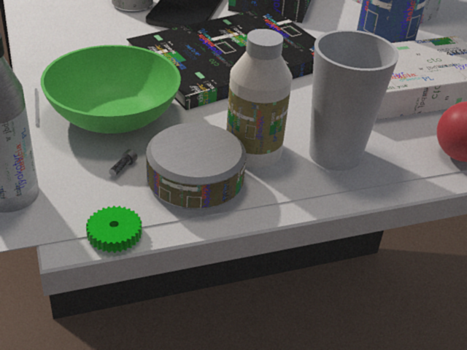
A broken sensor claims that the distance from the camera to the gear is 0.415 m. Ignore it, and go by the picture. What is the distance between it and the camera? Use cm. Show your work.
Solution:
Real size: about 4.3 cm
Opposite edges: (86, 229), (141, 229)
Apparent size = 141 - 86 = 55 px
Focal length: about 650 px
Distance from the camera = focal length * real size / apparent size = 650 * 4.3 / 55 = 50.8 cm
